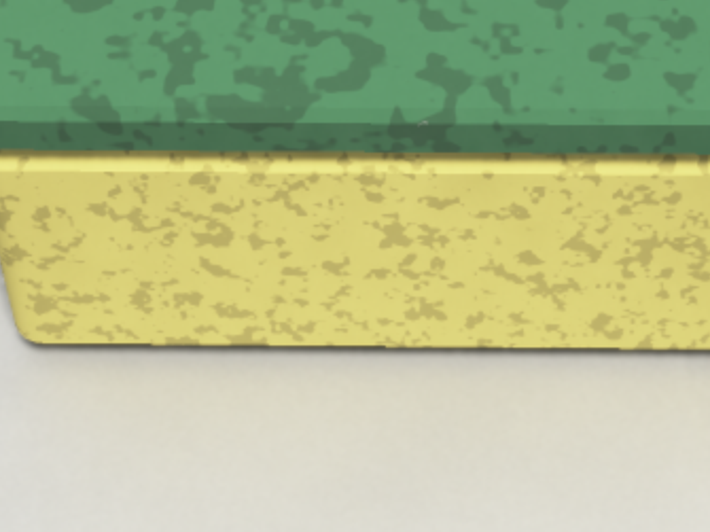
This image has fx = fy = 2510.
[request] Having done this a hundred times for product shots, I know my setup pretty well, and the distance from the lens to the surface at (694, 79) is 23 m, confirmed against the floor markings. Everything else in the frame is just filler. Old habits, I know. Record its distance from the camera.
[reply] About 22.6 centimeters, going by the photo. Is 23 m a typo?
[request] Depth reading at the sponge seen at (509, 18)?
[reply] 23.2 centimeters.
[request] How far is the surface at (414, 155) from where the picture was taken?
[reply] 23.1 centimeters.
